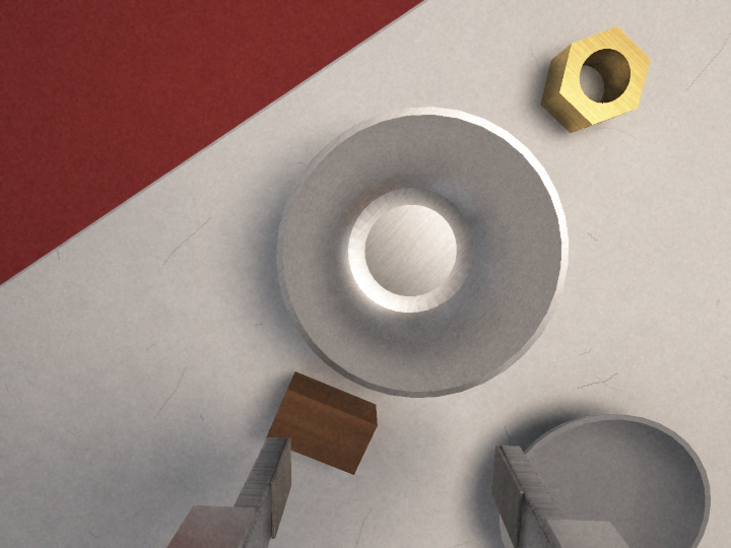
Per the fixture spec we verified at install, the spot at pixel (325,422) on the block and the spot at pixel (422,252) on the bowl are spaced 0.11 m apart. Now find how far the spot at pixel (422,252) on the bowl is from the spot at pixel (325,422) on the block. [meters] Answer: 0.11 m
